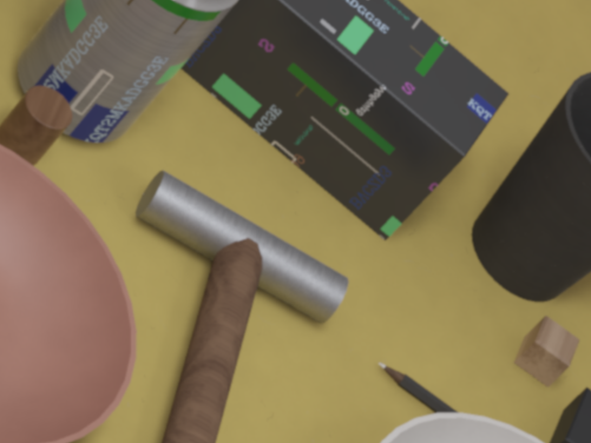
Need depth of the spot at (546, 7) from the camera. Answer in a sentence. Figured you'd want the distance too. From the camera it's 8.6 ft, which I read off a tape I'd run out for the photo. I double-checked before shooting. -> The camera is 8.6 ft from the spot at (546, 7).
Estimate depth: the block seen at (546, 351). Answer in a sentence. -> It's 7.8 ft away.
